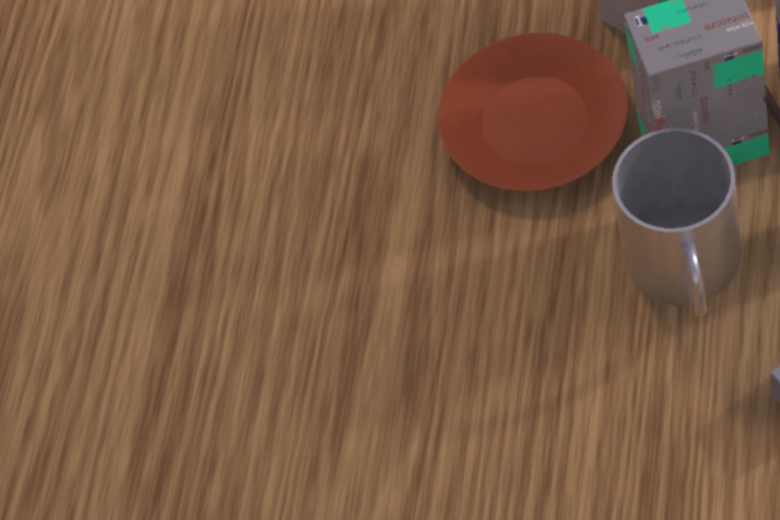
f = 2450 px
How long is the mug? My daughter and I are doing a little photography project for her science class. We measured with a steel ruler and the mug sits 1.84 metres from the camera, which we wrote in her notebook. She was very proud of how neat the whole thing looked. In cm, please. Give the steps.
Distance: about 184.0 cm (from the question)
Edge pixels: (667, 128), (689, 303)
Apparent size = sqrt((689 - 667)^2 + (303 - 128)^2) = 176 px
Real size = distance * apparent size / focal length = 184.0 * 176 / 2450 = 13.2 cm
